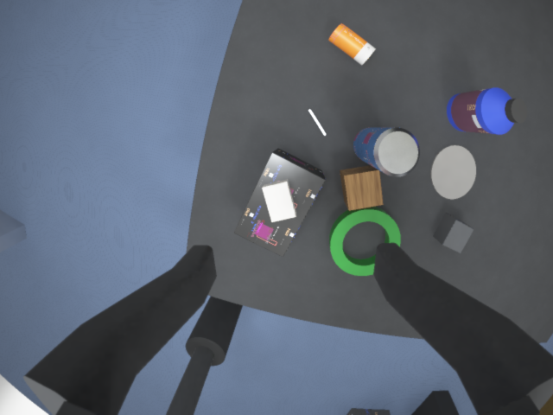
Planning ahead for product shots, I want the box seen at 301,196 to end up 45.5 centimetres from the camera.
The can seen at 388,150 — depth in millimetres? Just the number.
263
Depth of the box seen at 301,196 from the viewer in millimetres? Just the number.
344
